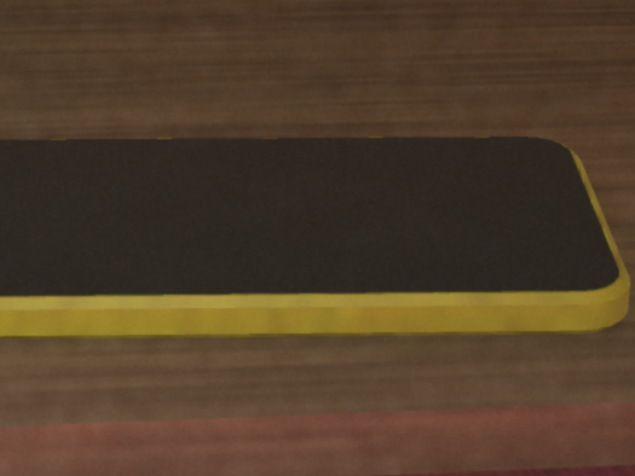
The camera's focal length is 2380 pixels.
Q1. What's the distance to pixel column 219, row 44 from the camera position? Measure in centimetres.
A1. 52.8

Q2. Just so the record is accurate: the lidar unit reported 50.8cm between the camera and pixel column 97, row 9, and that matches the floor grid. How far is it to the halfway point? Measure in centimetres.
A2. 25.4

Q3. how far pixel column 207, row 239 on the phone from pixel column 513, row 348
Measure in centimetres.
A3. 5.4

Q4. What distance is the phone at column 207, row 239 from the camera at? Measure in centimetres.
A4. 39

